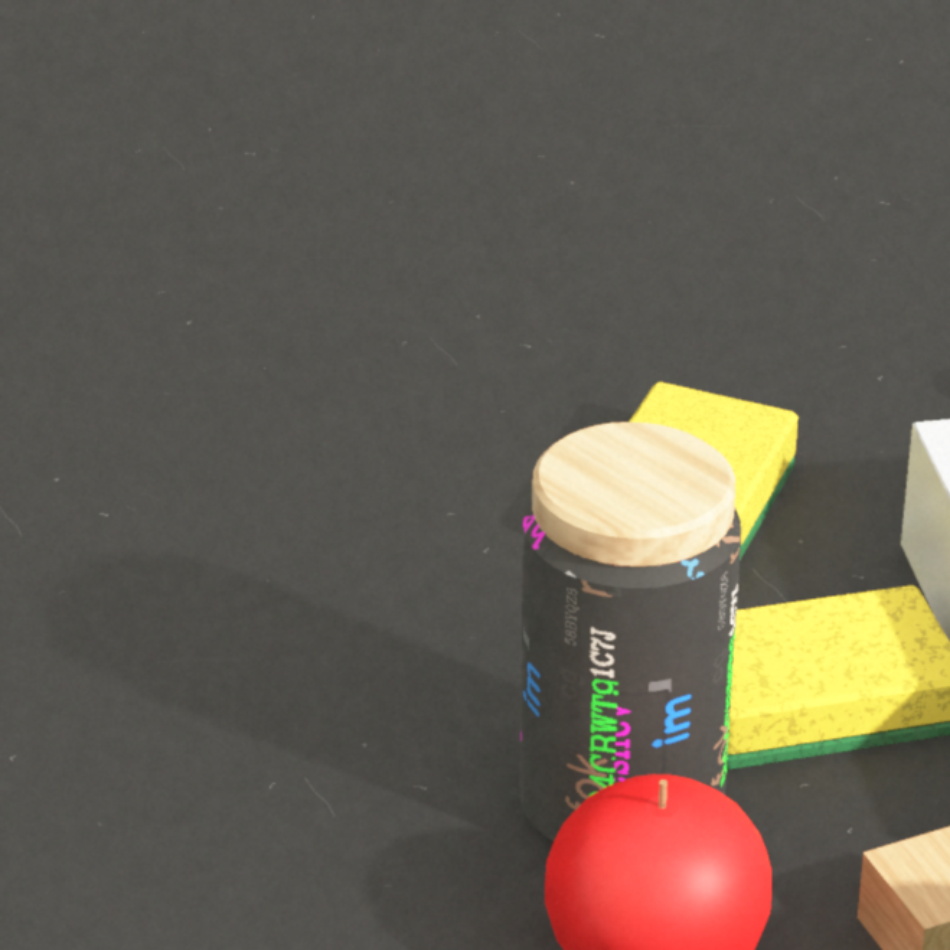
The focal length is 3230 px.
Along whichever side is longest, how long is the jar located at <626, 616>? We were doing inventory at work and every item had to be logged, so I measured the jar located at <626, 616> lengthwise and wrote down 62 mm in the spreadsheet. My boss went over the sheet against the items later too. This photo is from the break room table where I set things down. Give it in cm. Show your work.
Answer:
Actual size = 6.2 cm (as stated)
There's nothing to calculate: the length is 6.2 cm.
